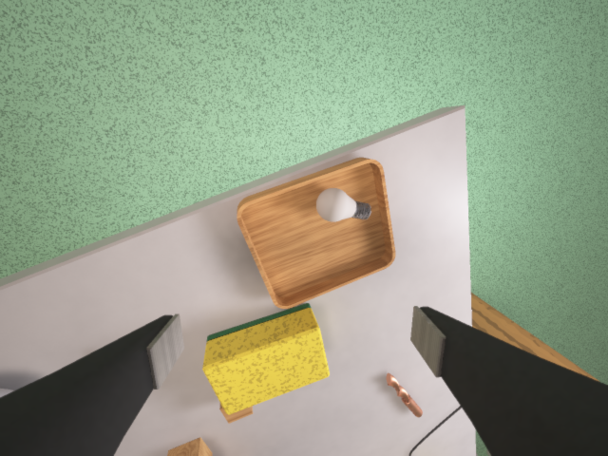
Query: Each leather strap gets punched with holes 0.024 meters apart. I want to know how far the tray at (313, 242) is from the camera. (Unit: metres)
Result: 0.211 meters.
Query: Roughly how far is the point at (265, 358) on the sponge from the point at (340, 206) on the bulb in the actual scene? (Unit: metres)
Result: 0.138 meters.
